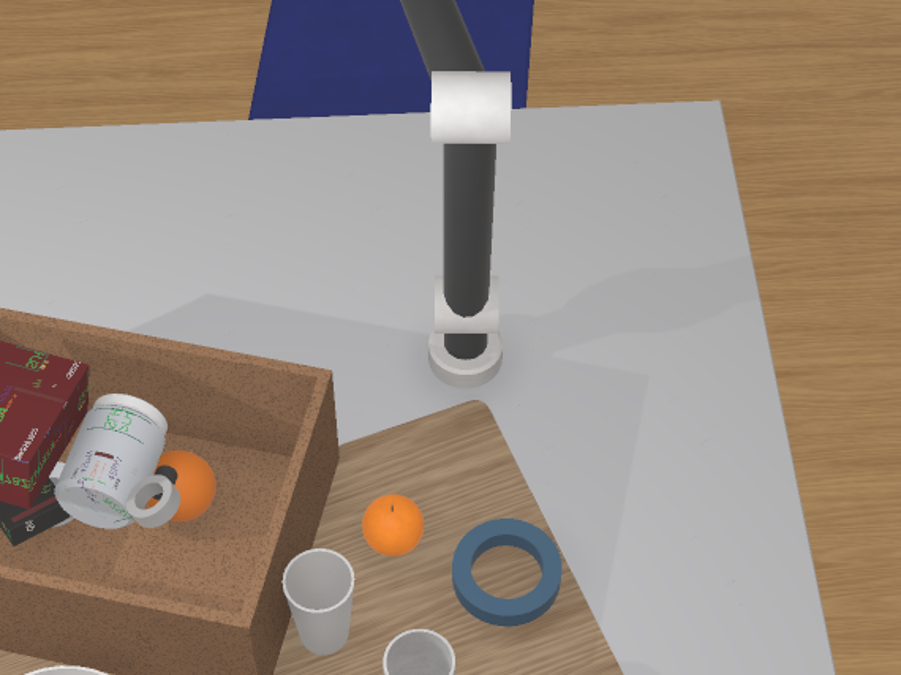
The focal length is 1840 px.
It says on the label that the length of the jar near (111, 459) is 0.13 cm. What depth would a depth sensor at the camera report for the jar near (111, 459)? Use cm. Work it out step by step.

0.13 cm can't be right, so I'll go by the picture.
Physical span ≈ 13.5 cm
Endpoints: (86, 522), (138, 399)
Span in pixels = √((138 - 86)² + (522 - 399)²) = 134 px
Depth = focal length · physical span / span in pixels = 1840 · 13.5 / 134 = 185.4 cm
